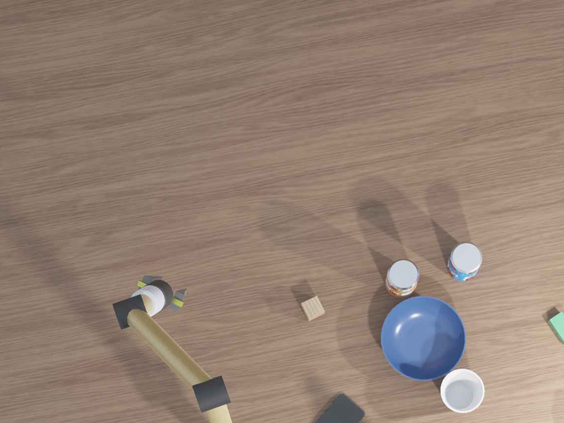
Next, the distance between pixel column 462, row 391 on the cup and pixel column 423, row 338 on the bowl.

about 0.5ft

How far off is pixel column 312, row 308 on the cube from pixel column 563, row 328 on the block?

about 1.7ft

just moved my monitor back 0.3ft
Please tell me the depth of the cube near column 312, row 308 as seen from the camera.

about 16.4ft

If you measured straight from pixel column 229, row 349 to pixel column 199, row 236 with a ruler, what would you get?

about 0.8ft

